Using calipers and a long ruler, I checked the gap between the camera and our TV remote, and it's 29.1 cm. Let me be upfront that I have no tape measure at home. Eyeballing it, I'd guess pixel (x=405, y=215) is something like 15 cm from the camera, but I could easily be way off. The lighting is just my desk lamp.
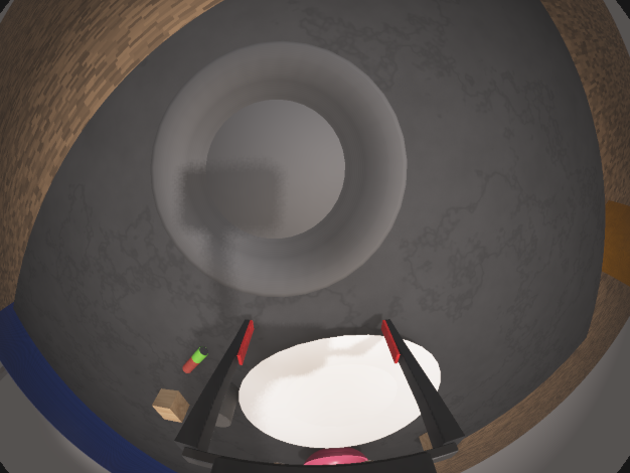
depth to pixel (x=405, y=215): 16.5 cm
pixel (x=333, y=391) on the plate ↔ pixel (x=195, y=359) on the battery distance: 14.1 cm
